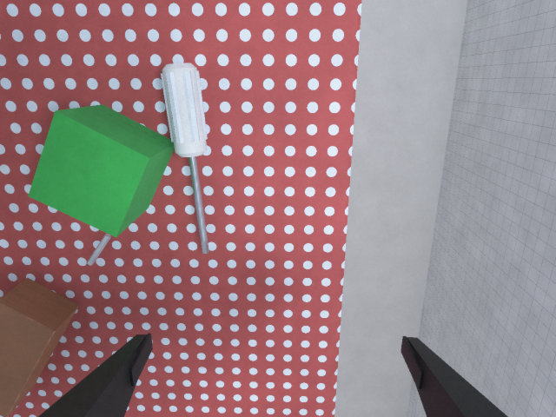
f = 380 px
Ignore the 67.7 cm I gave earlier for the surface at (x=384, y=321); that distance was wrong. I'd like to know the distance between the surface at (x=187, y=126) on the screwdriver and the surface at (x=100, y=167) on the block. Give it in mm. about 58 millimetres
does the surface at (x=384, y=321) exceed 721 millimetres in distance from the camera yes
